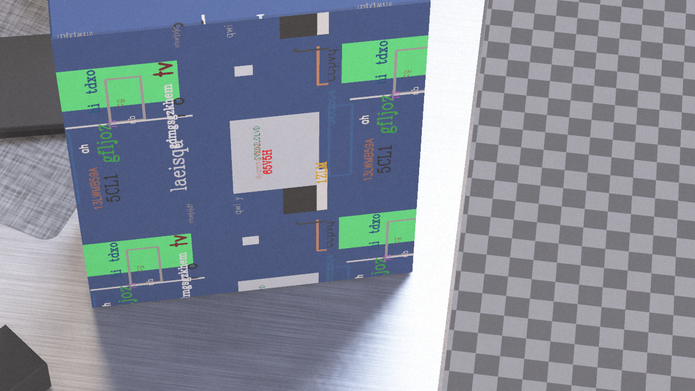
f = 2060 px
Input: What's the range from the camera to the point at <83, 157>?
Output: Approx. 96.7 cm.
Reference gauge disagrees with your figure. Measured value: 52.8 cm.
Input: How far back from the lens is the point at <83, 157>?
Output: 52.8 cm.
